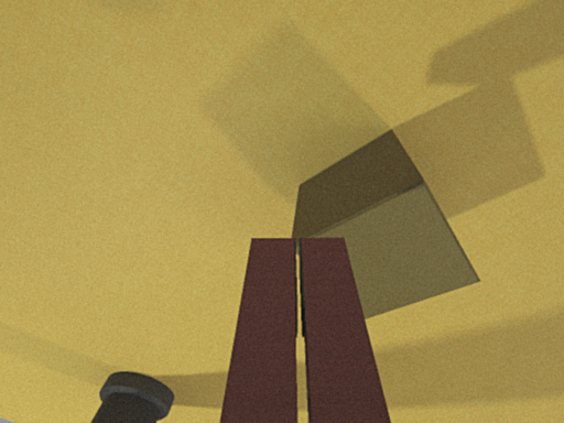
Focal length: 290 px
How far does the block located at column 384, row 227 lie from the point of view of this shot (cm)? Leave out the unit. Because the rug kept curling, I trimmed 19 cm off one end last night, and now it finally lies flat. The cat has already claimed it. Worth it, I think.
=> 11.8
